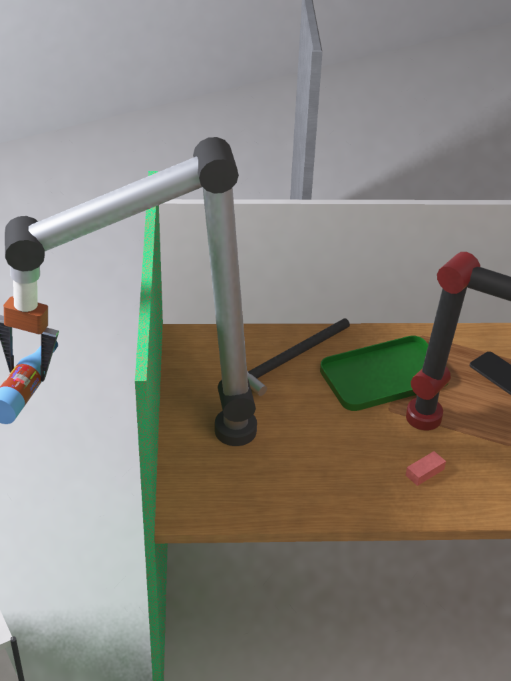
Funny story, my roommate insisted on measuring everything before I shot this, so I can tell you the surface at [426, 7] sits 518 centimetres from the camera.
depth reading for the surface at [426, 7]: 518 centimetres
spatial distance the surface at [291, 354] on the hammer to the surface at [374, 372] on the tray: 20 centimetres
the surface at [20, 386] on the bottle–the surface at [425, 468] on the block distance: 85 centimetres
